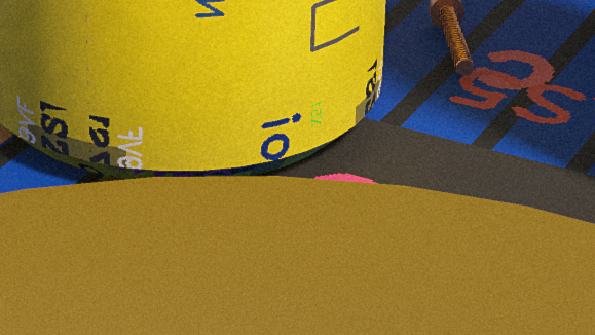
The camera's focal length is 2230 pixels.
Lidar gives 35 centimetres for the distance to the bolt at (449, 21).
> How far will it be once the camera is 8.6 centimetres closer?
26.4 centimetres
